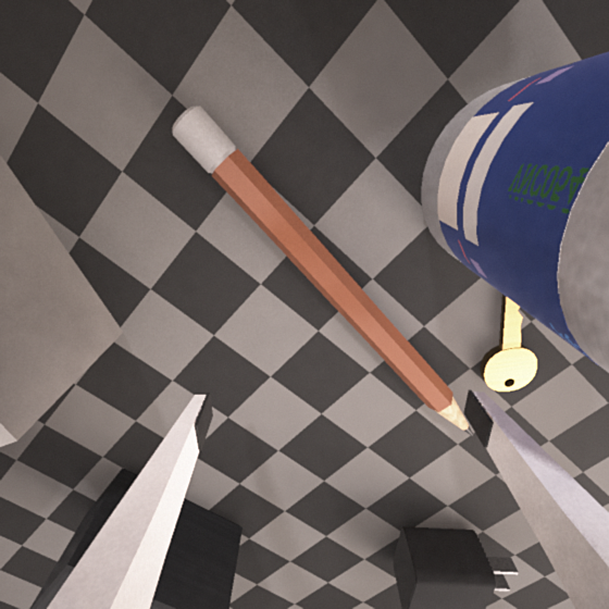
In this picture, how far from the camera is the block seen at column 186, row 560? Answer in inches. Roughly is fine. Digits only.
6
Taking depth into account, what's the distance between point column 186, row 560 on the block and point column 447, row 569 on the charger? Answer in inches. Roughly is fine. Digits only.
4
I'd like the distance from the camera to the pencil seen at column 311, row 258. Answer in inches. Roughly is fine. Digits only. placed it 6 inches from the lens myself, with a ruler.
6
